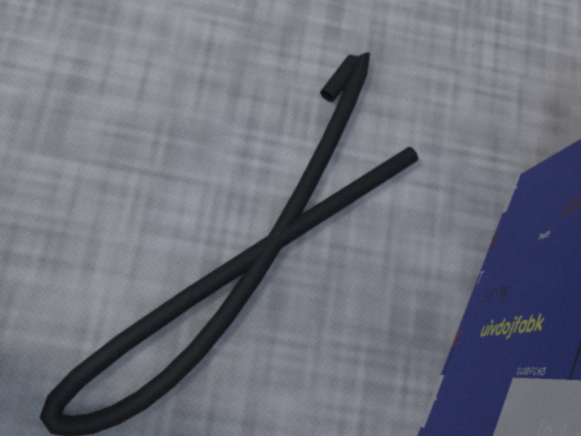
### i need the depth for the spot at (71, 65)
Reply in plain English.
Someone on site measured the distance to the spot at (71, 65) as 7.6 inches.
You said it's 7.6 inches.

